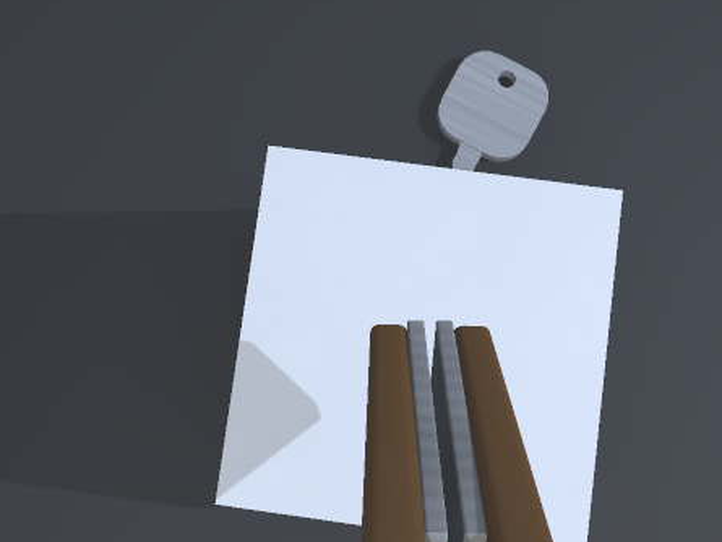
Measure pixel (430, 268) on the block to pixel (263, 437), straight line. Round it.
0.04 meters.
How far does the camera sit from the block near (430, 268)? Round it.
0.13 meters.
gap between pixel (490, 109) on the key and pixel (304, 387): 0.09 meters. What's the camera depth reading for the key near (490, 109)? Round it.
0.18 meters.
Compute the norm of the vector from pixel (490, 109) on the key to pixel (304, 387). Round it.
0.09 meters.
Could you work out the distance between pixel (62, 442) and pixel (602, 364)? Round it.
0.12 meters.
